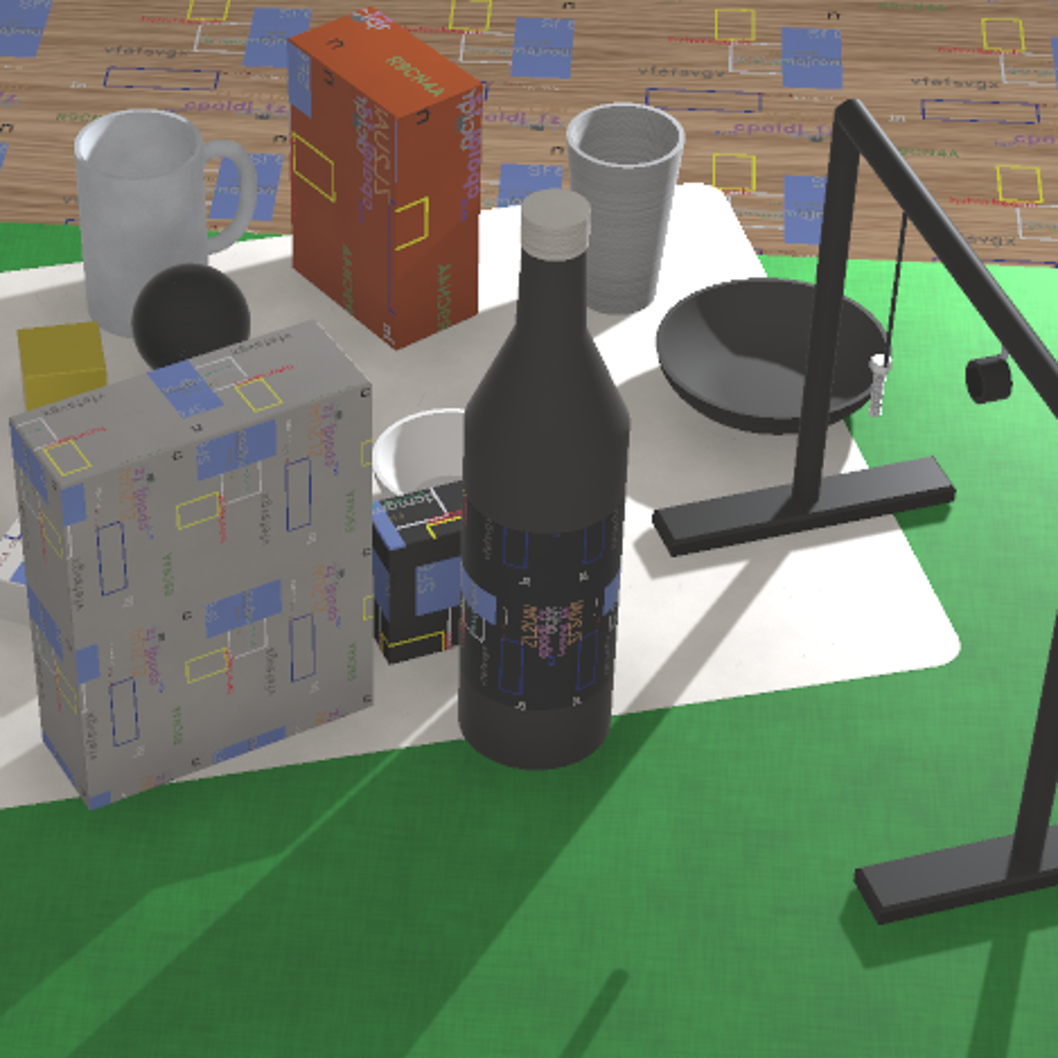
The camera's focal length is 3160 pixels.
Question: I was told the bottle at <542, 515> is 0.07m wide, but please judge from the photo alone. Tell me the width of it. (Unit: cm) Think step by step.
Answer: Distance from the camera ≈ 144.1 cm
Endpoints: (462, 477), (624, 481)
Apparent span = √((624 - 462)² + (481 - 477)²) = 162 px
Actual span = distance from the camera × apparent span / focal length = 144.1 × 162 / 3160 = 7.4 cm
